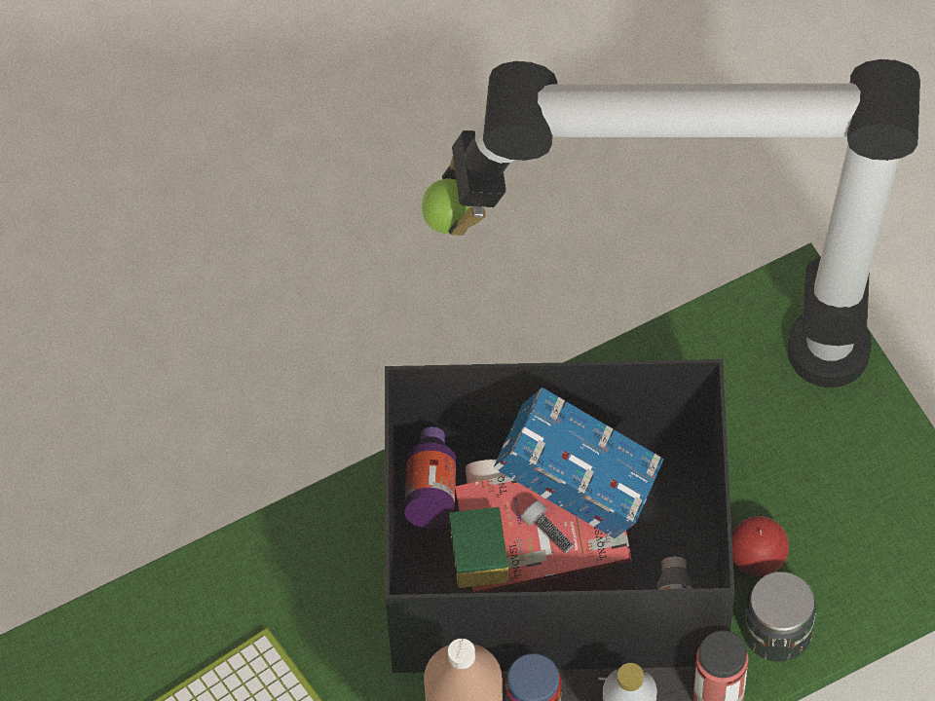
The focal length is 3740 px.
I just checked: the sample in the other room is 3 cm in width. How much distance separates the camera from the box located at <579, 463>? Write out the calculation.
Physical span ~ 10.8 cm
Opposite edges: (555, 503), (602, 423)
Apparent span = sqrt((602 - 555)**2 + (503 - 423)**2) = 93 px
Depth = focal length * physical span / apparent span = 3740 * 10.8 / 93 = 434.3 cm
